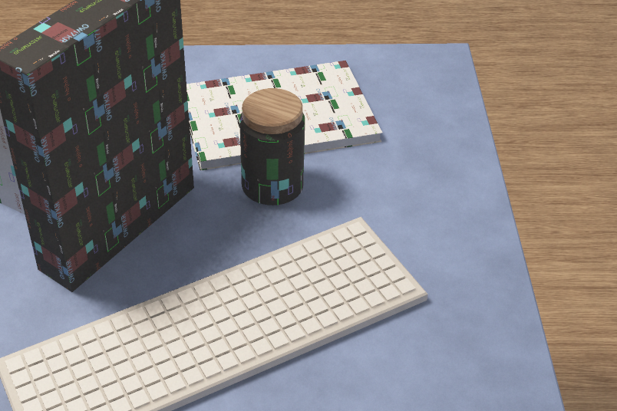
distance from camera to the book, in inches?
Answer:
51 in
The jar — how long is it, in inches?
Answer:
5 in
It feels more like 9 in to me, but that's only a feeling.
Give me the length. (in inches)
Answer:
5 in
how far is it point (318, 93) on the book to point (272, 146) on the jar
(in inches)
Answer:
9 in
